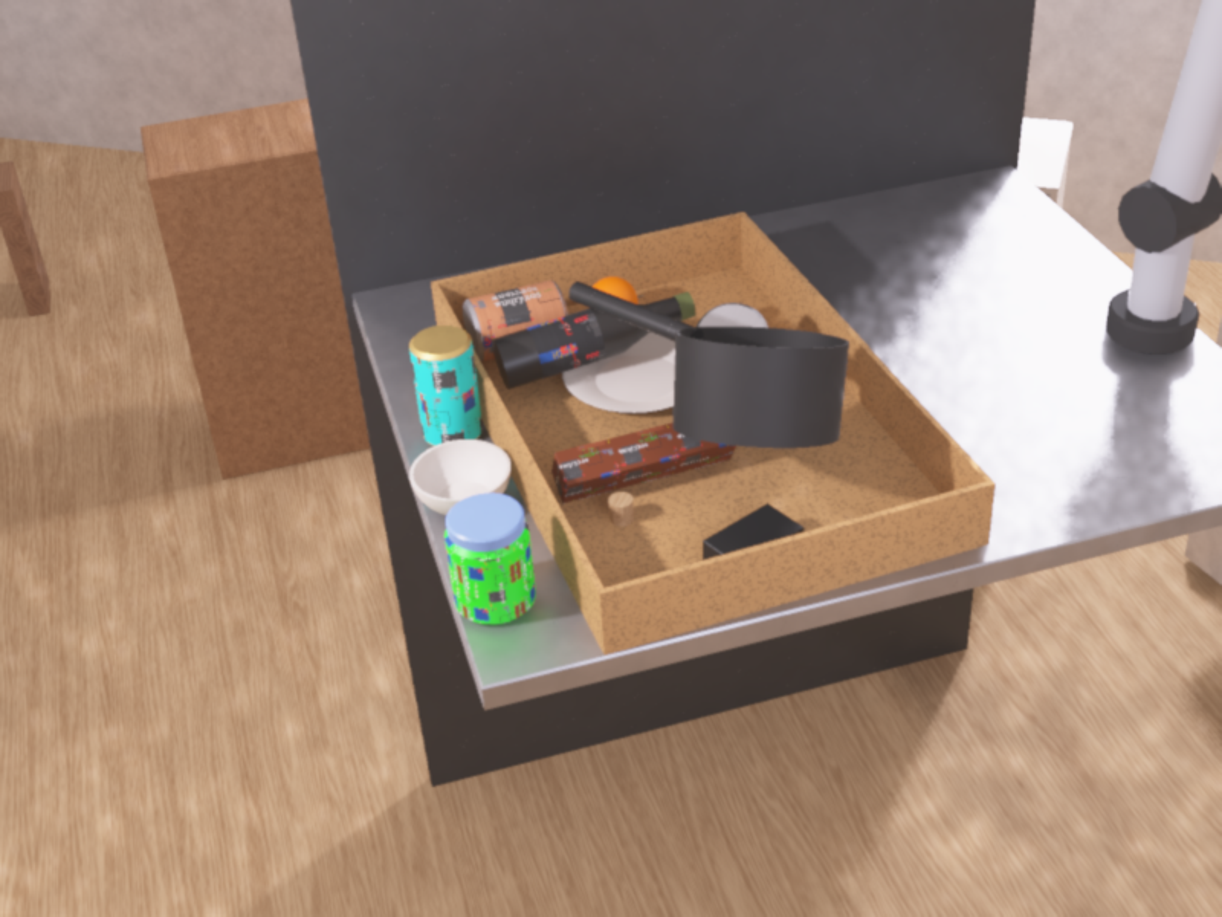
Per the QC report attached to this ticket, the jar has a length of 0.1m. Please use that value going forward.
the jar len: 0.1m
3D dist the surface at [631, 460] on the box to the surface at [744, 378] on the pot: 0.15m
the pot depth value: 1.23m
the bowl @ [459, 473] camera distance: 1.39m
